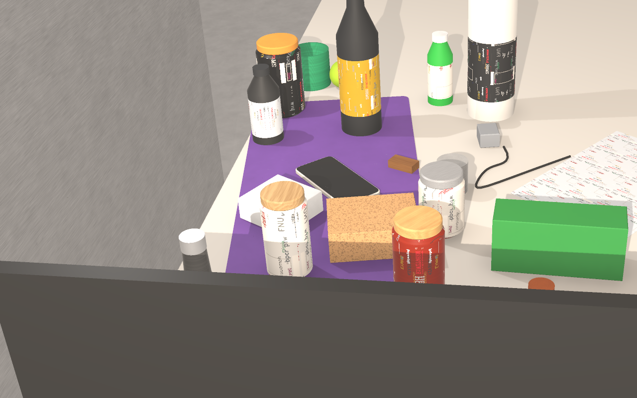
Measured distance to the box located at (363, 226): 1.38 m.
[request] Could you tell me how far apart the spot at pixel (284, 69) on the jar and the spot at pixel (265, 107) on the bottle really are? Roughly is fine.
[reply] ~0.11 m
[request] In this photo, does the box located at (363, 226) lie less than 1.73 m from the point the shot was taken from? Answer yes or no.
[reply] Yes
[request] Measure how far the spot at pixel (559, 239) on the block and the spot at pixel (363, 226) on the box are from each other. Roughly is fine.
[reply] ~0.28 m
